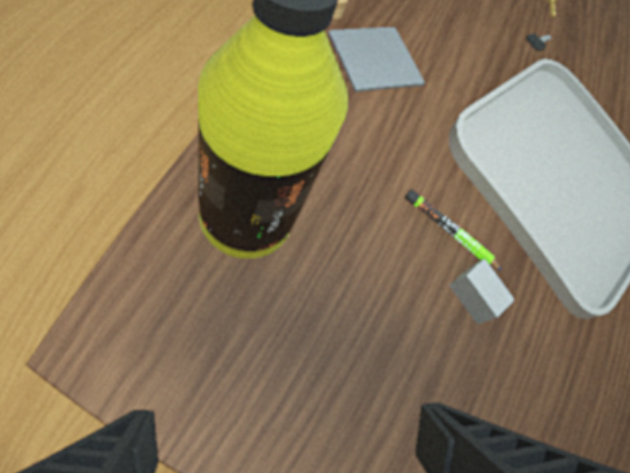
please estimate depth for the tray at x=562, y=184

41.4 centimeters.

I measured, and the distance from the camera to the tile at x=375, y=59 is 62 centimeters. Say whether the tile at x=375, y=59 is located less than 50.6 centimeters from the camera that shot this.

No.

